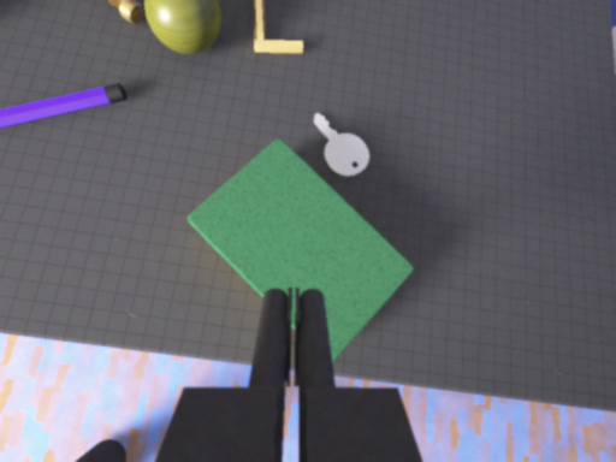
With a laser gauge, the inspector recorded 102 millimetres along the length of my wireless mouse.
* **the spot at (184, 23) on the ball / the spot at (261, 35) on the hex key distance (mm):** 49
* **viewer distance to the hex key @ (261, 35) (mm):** 207
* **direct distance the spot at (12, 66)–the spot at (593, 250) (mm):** 359
